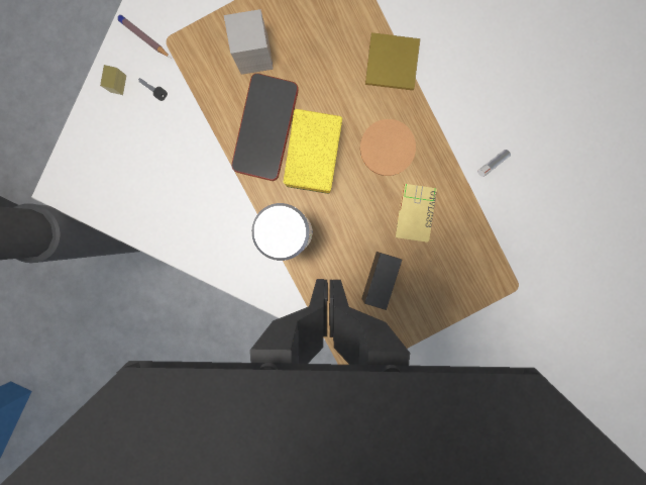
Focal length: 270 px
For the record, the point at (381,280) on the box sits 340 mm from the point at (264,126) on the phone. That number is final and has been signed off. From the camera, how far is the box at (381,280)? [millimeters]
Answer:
459 mm
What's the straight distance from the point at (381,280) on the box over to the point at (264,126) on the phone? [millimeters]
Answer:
340 mm
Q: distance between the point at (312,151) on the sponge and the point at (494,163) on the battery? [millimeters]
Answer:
324 mm
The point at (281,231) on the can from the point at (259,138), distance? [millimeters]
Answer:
220 mm
